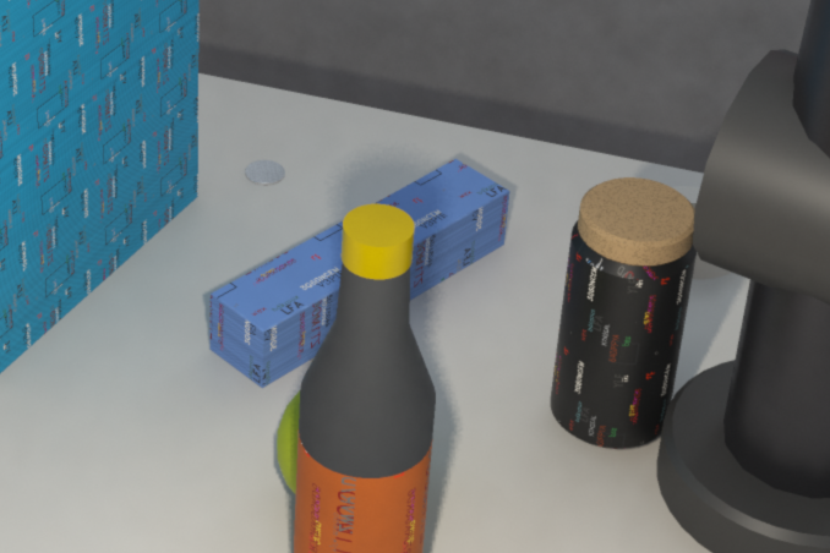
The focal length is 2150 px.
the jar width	0.06 meters.
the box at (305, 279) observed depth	1.17 meters.
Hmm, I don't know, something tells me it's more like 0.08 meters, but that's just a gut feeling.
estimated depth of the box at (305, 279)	1.17 meters.
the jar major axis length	0.14 meters.
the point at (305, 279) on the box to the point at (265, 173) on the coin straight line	0.16 meters.
